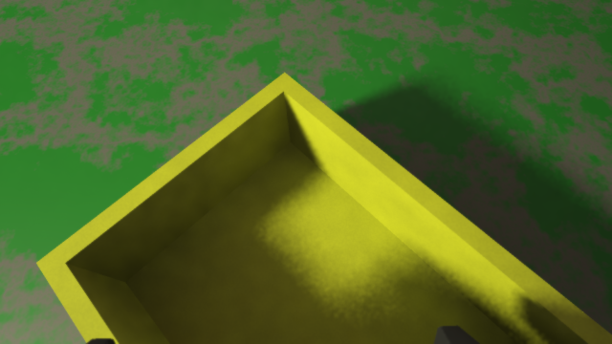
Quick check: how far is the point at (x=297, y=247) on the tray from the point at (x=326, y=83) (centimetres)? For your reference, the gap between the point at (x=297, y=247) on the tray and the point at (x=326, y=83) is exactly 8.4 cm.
8.4 cm

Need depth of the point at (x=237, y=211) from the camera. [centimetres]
14.9 cm

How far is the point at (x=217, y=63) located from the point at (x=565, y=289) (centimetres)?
18.2 cm

